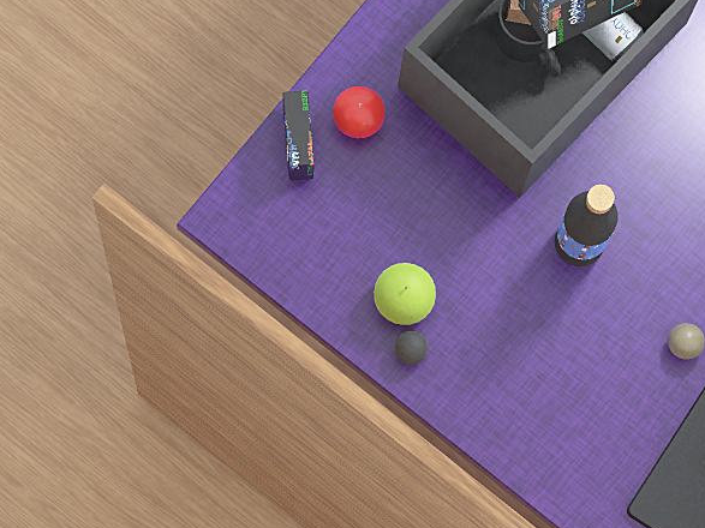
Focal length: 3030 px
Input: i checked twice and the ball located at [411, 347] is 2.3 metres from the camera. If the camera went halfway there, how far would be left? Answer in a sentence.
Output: That would be 1.15 metres.
